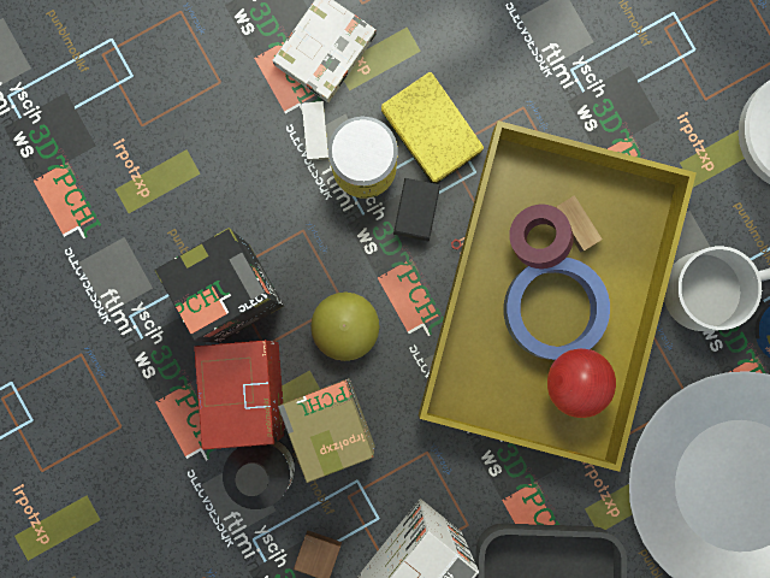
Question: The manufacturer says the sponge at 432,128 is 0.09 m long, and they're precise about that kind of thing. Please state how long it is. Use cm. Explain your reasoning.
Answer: Actual span = 9.0 cm (as stated)
No estimate is needed, so the answer is 9.0 cm.
